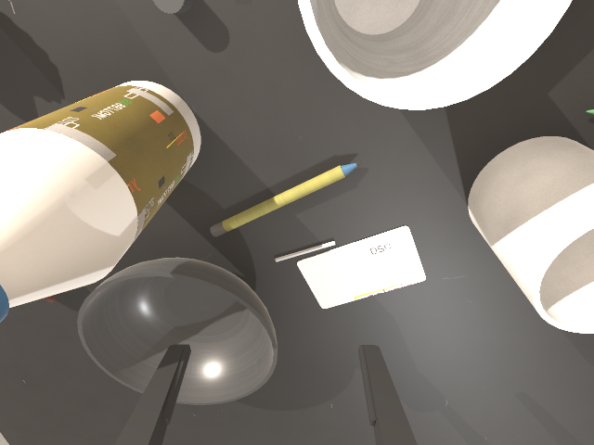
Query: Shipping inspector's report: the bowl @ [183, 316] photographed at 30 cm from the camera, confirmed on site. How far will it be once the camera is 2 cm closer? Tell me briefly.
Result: It works out to 28 cm.
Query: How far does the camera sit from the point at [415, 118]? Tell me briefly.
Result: The camera is 20.7 cm from the point at [415, 118].
